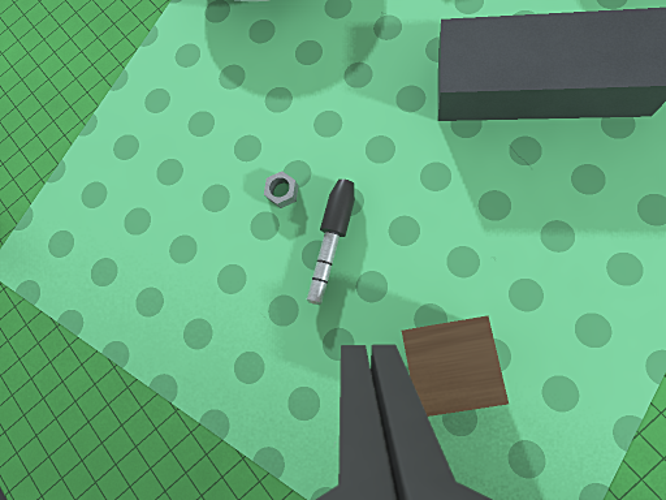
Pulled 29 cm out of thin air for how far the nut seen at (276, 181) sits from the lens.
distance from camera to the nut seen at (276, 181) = 21.8 cm.
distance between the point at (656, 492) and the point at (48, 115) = 30.3 cm.
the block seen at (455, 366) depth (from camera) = 16.3 cm.
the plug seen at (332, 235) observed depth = 20.4 cm.
